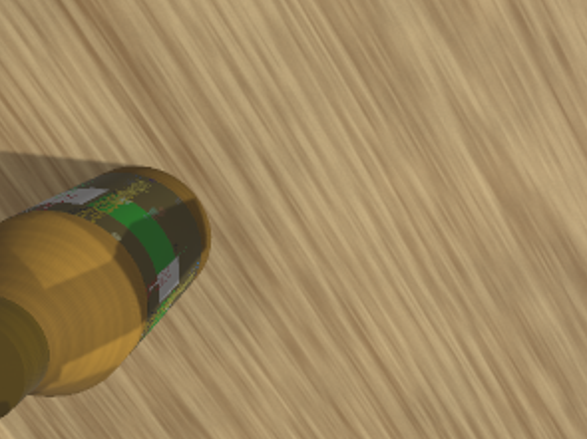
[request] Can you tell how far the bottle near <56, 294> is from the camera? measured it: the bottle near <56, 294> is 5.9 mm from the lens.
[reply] 5.9 mm can't be right. It looks like about 219 mm.
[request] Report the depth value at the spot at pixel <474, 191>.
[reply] 299 mm
